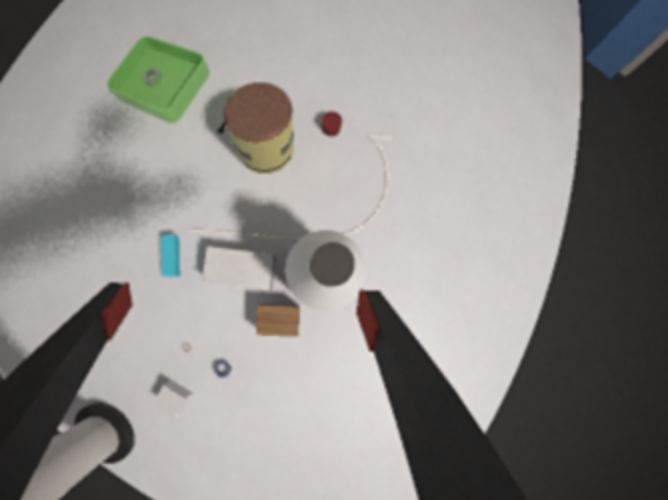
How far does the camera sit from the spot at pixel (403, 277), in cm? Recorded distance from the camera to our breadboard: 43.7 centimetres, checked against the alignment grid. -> roughly 45.1 centimetres
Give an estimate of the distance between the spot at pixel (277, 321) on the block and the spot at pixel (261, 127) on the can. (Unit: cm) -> roughly 20.6 centimetres
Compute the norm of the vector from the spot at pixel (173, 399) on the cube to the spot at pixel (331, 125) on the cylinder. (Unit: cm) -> roughly 39.2 centimetres
